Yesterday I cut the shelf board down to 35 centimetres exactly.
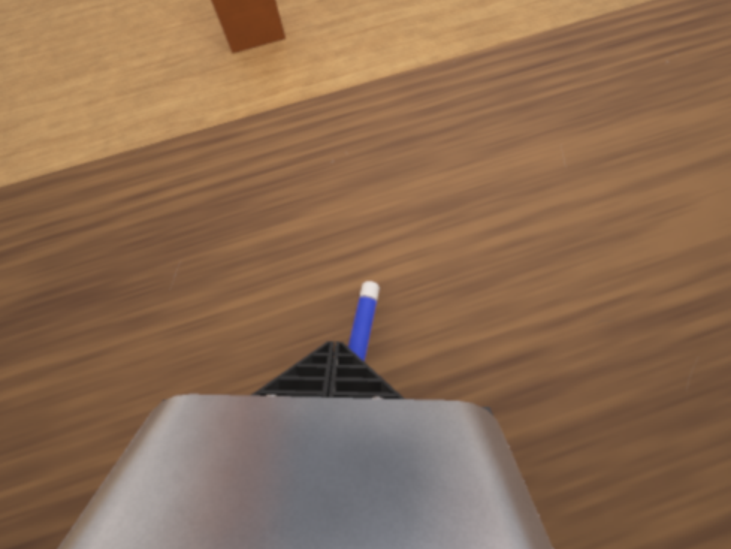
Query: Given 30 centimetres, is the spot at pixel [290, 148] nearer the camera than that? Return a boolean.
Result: True
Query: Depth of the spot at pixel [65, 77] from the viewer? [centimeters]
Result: It's roughly 152.9 centimetres from the lens.
